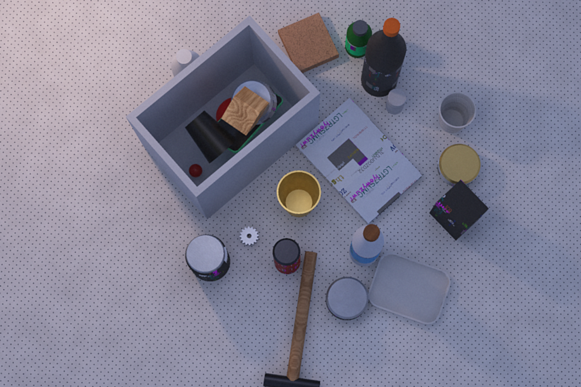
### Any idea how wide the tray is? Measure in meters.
0.15 m

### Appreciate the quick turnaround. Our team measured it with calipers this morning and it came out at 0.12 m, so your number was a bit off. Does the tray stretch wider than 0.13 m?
no

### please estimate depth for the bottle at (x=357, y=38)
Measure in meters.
1.61 m

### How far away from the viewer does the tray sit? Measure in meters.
1.62 m

